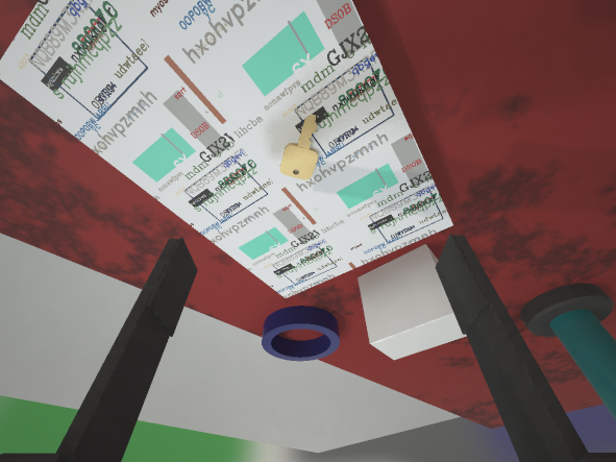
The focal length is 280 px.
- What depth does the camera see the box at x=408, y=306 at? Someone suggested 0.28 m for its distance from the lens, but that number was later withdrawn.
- approx. 0.247 m
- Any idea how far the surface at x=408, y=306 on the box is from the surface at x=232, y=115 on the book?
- approx. 0.205 m
